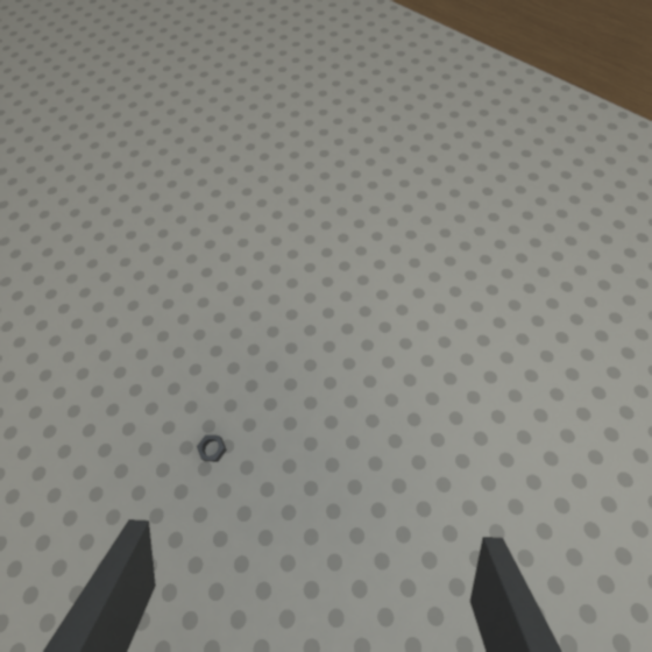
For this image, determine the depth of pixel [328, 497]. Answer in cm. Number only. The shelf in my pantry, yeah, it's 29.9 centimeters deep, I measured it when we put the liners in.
28.3
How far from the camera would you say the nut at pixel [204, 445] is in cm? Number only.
29.7
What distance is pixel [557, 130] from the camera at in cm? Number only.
41.4
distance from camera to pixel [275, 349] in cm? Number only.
33.1
